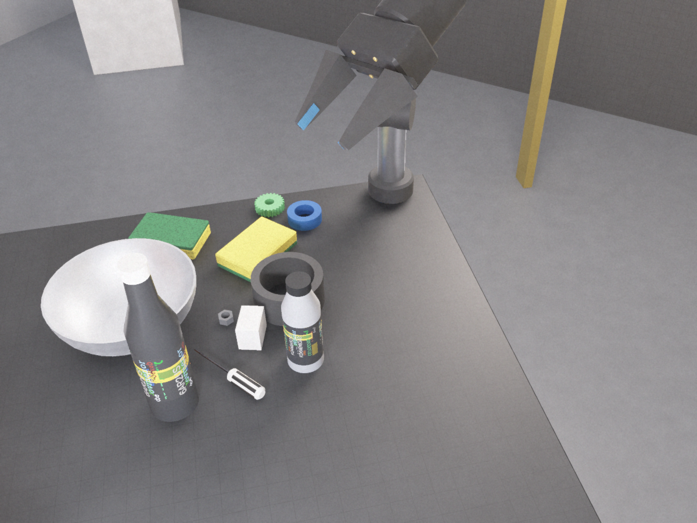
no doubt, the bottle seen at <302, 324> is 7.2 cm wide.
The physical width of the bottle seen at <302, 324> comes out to 7.2 cm.
